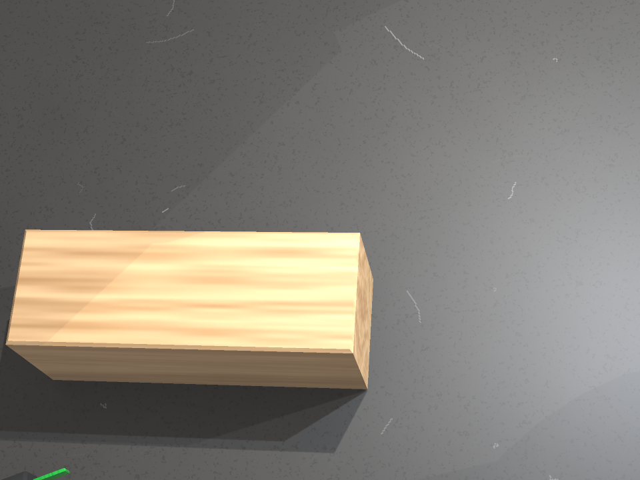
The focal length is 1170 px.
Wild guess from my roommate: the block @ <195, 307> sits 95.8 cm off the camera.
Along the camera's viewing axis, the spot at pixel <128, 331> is 51 cm out.
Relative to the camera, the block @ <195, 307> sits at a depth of 50.9 cm.
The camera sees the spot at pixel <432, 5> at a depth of 62.3 cm.
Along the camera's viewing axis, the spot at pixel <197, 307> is 50.9 cm out.
